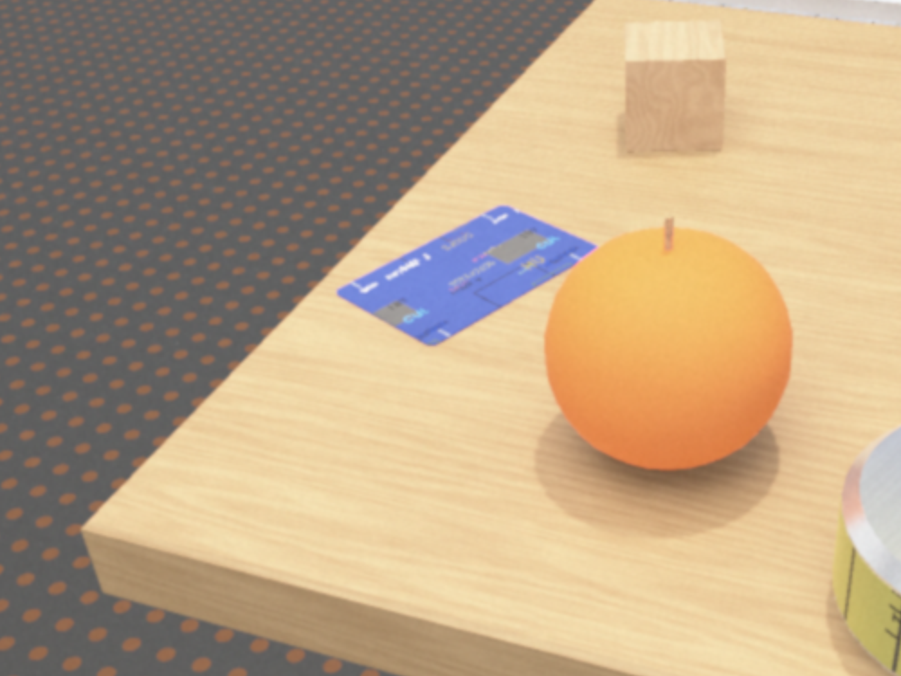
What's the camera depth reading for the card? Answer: 19.1 in
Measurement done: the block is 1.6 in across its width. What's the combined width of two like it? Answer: 3.2 in
